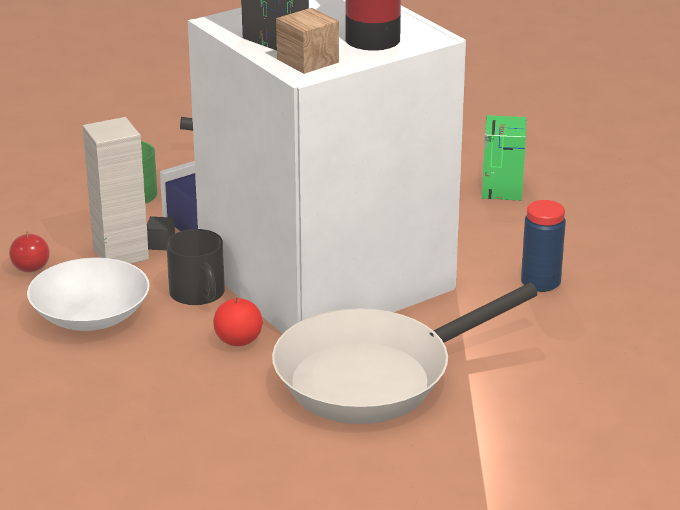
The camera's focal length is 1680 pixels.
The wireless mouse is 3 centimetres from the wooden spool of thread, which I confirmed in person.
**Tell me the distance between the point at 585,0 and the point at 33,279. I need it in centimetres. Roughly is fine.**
The distance is about 154 centimetres.

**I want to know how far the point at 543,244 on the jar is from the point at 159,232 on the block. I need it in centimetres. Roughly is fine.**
Just about 60 centimetres.

